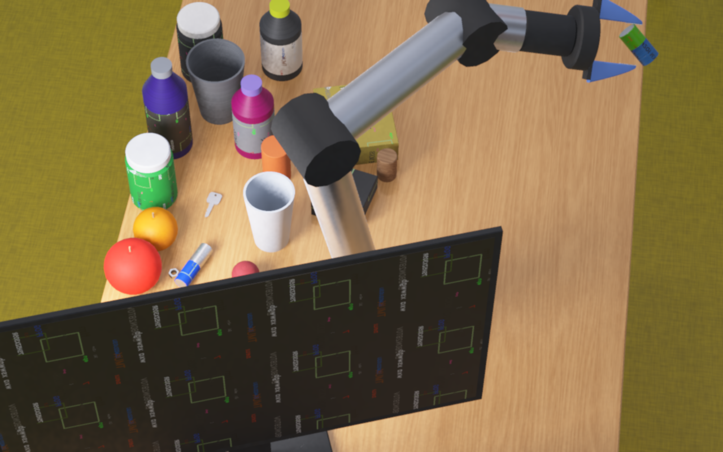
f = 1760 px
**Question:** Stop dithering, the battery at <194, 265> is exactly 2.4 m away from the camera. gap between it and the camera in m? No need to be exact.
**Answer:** 2.4 m

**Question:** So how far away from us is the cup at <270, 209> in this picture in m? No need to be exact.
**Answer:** about 2.4 m

